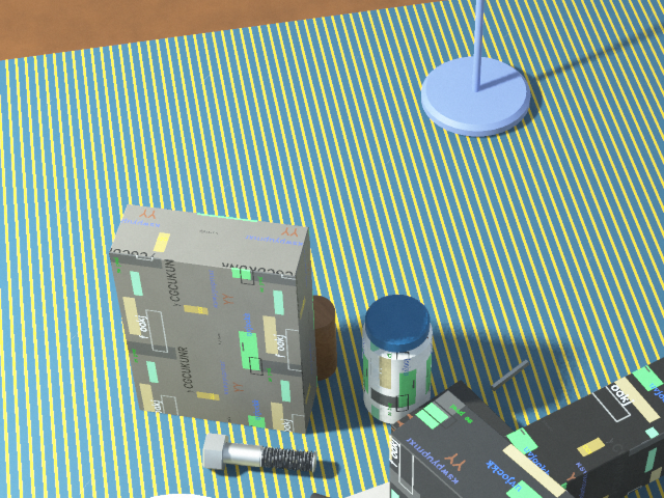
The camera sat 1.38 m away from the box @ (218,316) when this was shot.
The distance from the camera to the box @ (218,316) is 1.38 m.
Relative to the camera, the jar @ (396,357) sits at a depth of 1.41 m.
